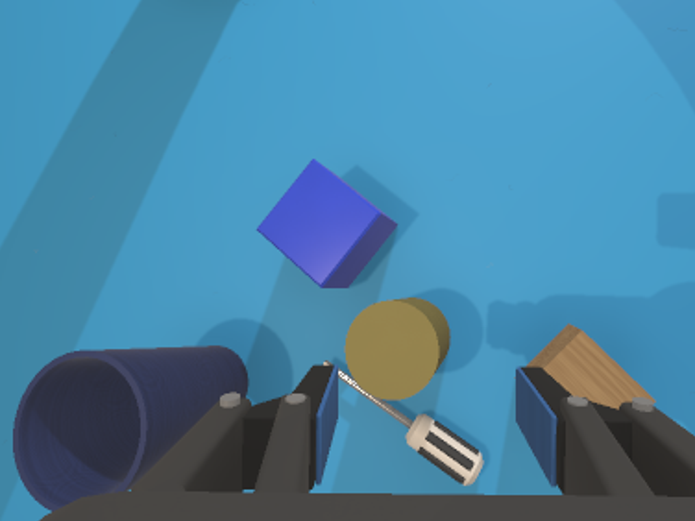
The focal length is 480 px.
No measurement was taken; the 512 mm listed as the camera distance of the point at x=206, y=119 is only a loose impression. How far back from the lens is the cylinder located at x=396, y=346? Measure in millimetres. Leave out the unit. 246
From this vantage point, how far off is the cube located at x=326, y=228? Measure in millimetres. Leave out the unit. 275
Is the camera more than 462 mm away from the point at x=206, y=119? No.
